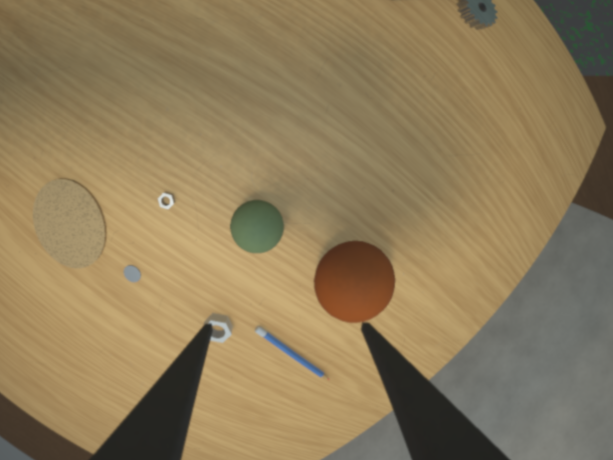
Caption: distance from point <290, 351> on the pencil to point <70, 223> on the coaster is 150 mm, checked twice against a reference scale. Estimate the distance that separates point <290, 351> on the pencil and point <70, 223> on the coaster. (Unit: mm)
150 mm
